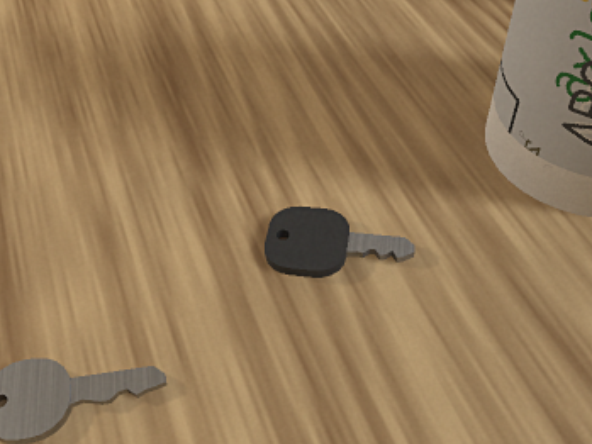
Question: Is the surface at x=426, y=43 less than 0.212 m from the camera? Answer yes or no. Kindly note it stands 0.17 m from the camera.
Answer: Yes

